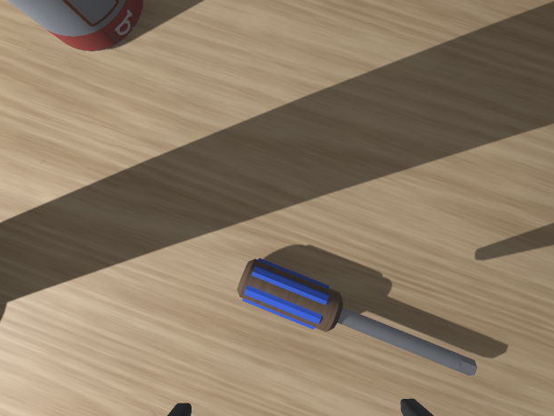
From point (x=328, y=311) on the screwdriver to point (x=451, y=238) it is 9 cm.
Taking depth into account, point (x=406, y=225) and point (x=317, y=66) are 11.4 cm apart.
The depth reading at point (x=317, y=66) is 22.4 cm.
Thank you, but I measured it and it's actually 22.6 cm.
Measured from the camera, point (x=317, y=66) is 22.6 cm away.
